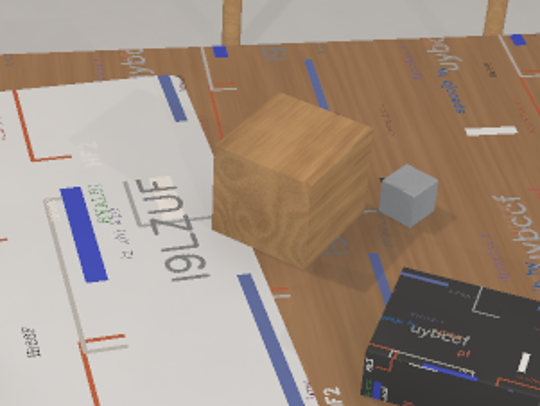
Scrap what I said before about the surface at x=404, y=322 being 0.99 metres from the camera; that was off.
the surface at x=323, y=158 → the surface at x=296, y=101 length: 0.056 metres
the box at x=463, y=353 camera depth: 0.716 metres
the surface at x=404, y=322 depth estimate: 0.732 metres
